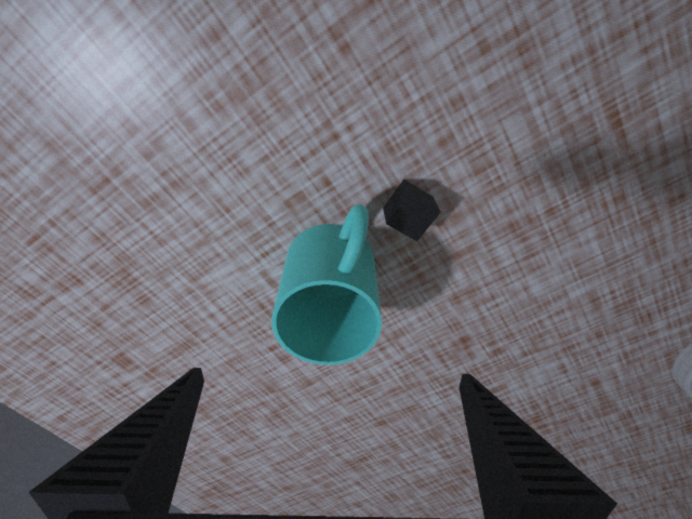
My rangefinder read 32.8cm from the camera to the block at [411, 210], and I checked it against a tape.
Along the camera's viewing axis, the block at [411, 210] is 32.8cm out.
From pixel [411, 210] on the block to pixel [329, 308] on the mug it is 13.3cm.
